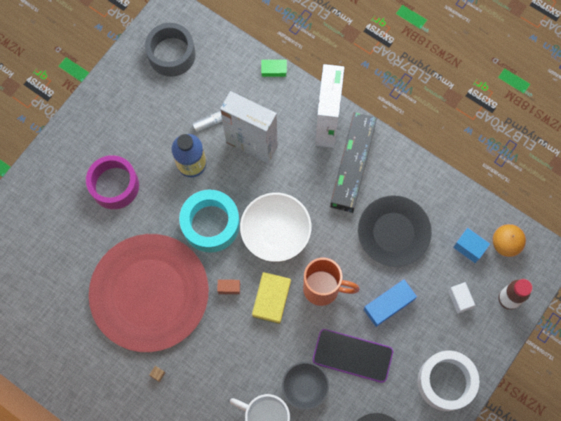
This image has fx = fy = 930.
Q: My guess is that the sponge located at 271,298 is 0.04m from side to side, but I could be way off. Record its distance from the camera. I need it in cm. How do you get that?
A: Actual size: about 5.4 cm
Opposite edges: (257, 294), (285, 301)
Size in the image = sqrt((285 - 257)^2 + (301 - 294)^2) = 29 px
Distance from the camera = focal length * actual size / size in the image = 930 * 5.4 / 29 = 173.2 cm
